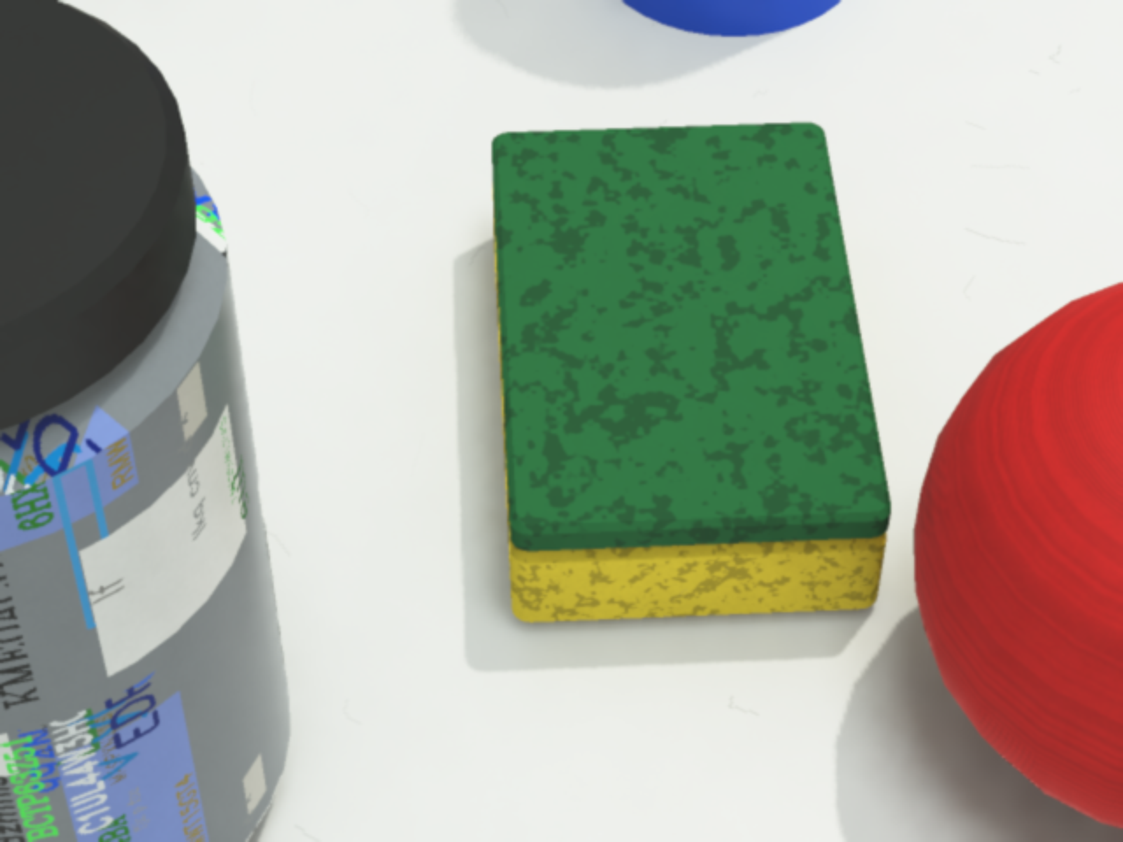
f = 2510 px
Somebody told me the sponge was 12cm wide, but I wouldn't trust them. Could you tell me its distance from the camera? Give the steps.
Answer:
True size ≈ 5.7 cm
Edge pixels: (500, 379), (866, 361)
Size in the image = √((866 - 500)² + (379 - 361)²) = 366 px
Depth = focal length × true size / size in the image = 2510 × 5.7 / 366 = 39.1 cm
